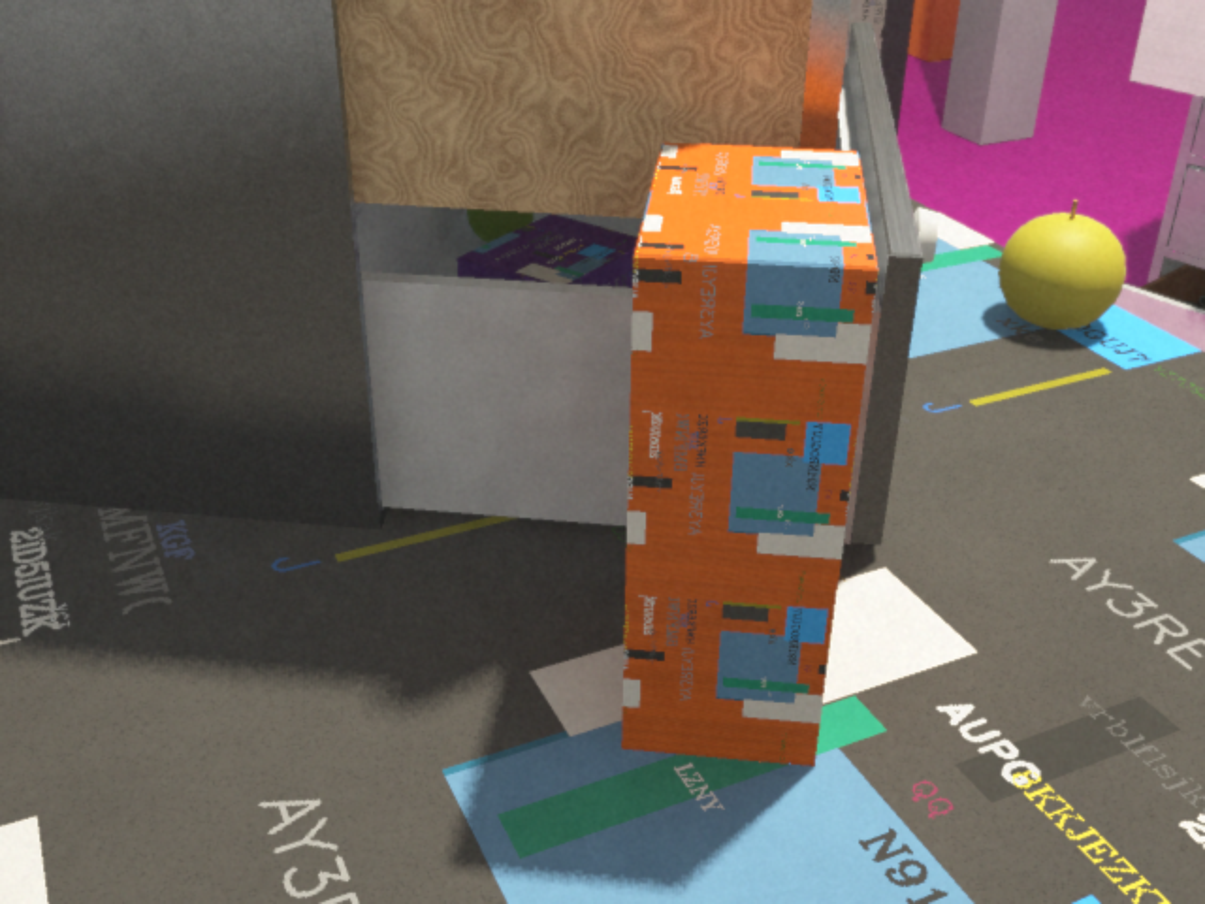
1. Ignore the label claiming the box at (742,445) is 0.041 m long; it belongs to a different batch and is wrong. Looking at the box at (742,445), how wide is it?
About 0.062 m.
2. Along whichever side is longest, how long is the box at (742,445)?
Roughly 0.195 m.
